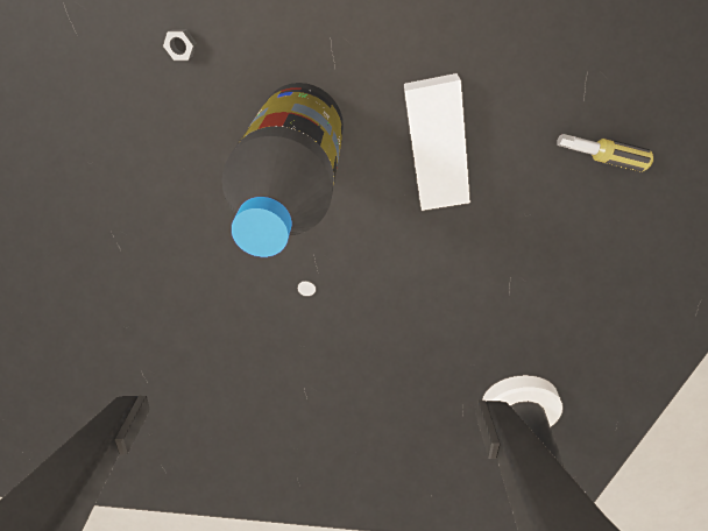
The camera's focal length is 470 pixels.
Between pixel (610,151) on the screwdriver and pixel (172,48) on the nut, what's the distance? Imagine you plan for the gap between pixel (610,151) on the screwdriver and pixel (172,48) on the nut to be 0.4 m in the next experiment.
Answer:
approximately 0.35 m
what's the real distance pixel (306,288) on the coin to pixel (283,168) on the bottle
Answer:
approximately 0.23 m
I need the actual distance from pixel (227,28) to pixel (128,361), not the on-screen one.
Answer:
approximately 0.4 m
